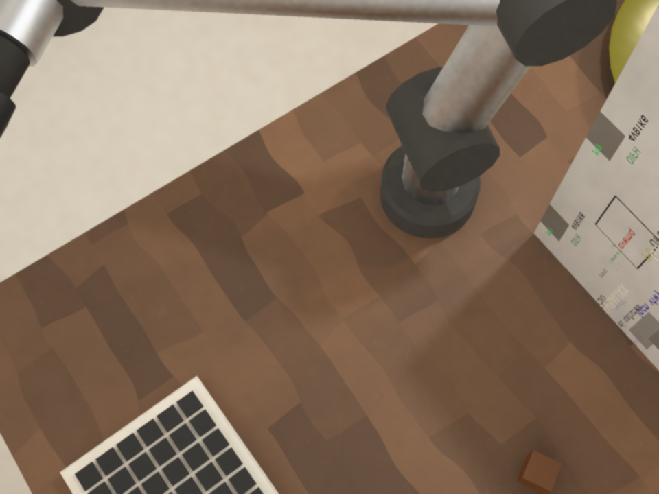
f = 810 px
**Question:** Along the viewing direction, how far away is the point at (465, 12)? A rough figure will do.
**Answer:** 0.51 meters

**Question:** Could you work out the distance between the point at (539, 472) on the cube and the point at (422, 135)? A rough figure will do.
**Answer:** 0.28 meters

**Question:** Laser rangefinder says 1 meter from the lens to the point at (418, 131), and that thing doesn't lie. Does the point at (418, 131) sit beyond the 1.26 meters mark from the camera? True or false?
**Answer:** false

